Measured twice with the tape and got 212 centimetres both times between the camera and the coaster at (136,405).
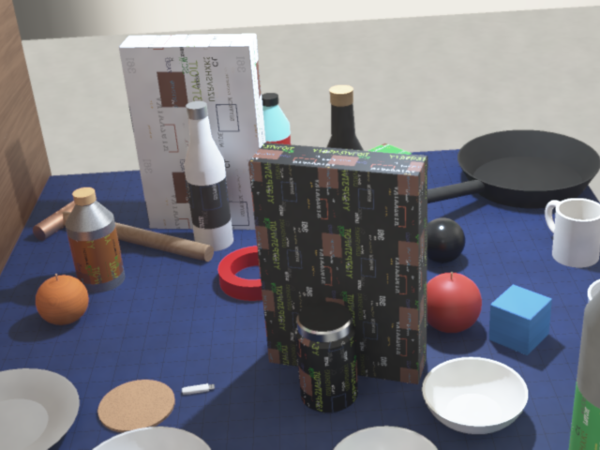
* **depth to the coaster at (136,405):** 212 centimetres
